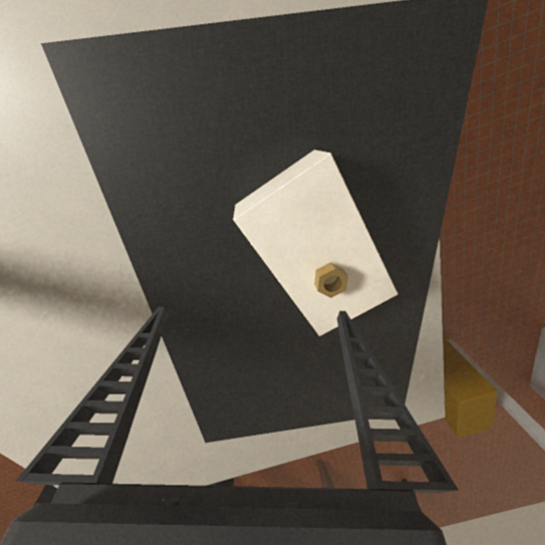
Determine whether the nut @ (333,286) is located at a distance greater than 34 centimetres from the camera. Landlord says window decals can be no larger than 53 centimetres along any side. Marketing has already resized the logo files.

no

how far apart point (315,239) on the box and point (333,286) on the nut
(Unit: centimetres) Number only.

6

